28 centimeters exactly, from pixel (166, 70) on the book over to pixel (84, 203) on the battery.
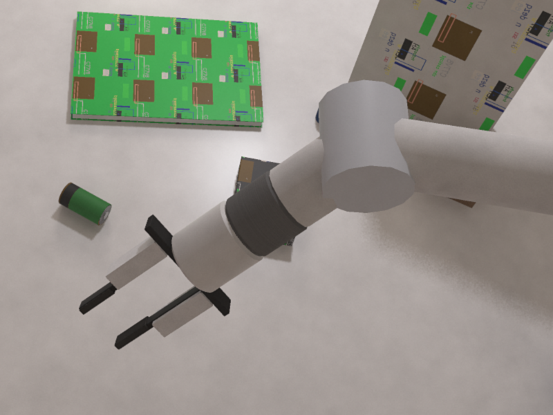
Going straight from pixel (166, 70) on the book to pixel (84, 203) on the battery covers 28 centimeters.
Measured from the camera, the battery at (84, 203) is 121.1 centimeters away.
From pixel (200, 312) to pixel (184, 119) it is 47.7 centimeters.
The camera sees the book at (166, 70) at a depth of 136.7 centimeters.
